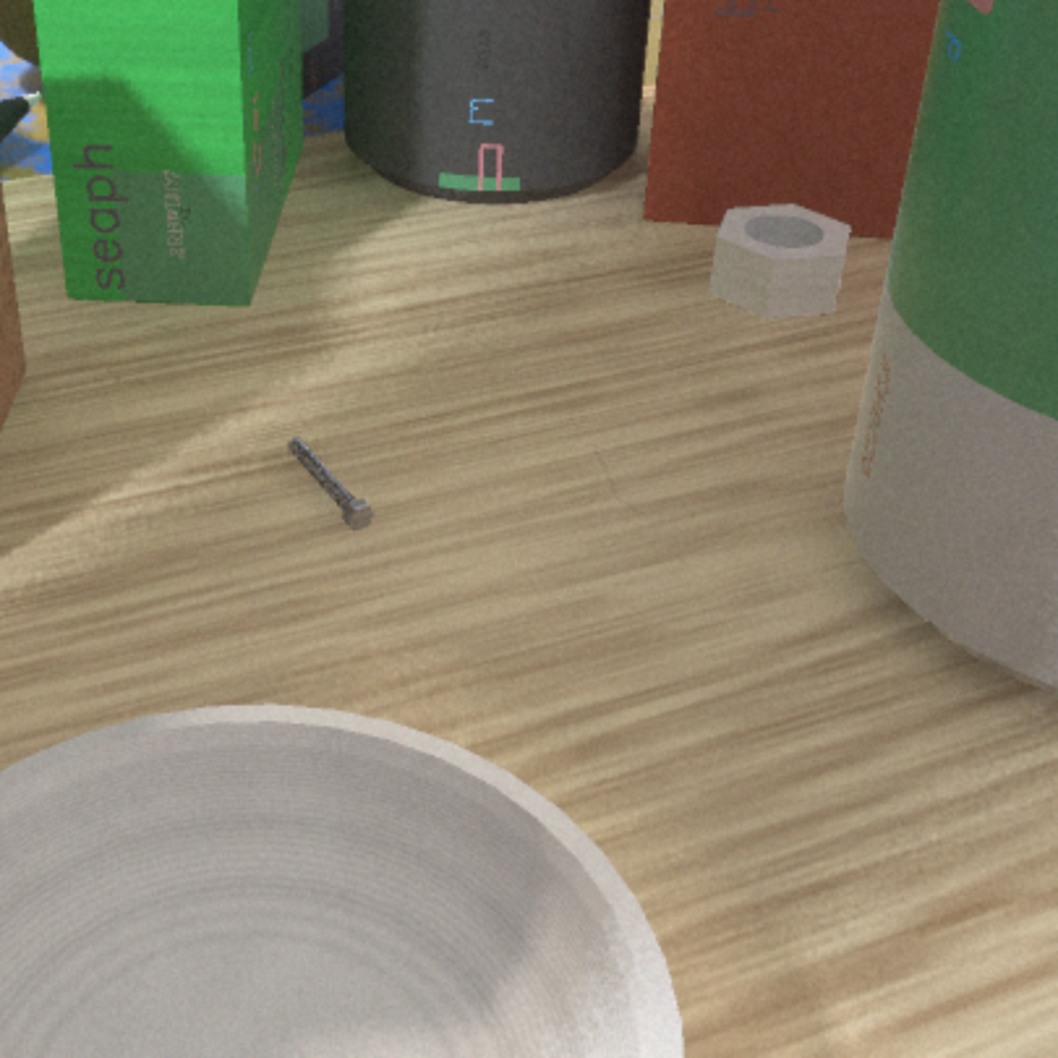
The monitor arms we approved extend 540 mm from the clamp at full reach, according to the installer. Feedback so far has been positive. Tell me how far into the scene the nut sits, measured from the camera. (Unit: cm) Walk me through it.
Actual span ≈ 2.5 cm
Edge pixels: (717, 250), (840, 272)
Apparent span = √((840 - 717)² + (272 - 250)²) = 125 px
Focal length ≈ 1560 px
Depth = focal length · actual span / apparent span = 1560 · 2.5 / 125 = 31.2 cm
